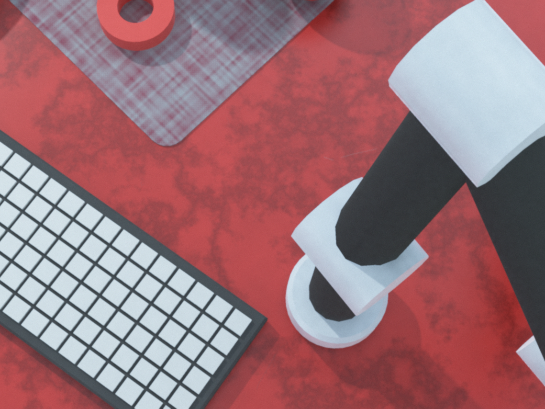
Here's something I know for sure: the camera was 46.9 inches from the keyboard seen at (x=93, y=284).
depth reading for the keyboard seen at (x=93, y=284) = 46.9 inches
